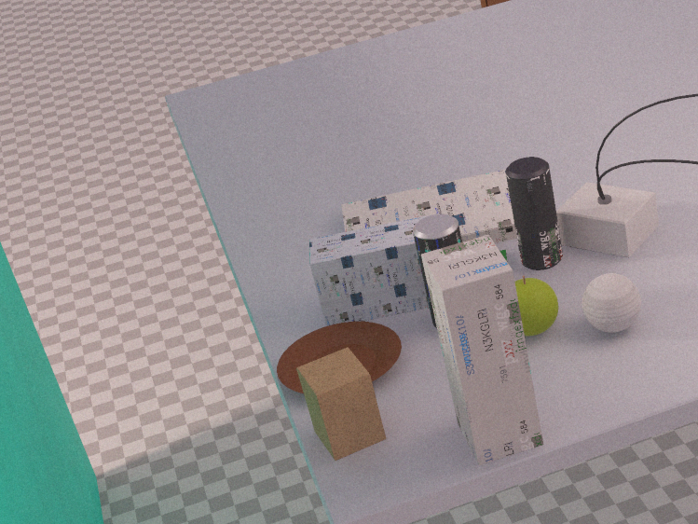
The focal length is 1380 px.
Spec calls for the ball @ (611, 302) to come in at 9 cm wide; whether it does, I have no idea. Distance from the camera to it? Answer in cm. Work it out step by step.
Actual span ≈ 6.5 cm
Endpoints: (590, 323), (632, 282)
Span in the image = √((632 − 590)² + (323 − 282)²) = 59 px
Depth = focal length × actual span / span in the image = 1380 × 6.5 / 59 = 152.0 cm
